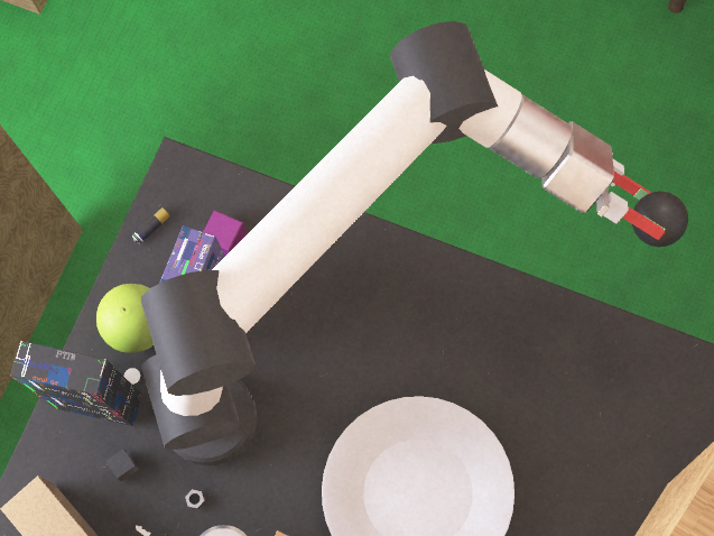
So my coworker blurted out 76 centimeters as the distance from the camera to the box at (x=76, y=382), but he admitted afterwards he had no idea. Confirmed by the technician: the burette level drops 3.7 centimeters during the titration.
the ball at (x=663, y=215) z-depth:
143 centimeters
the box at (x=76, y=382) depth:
148 centimeters
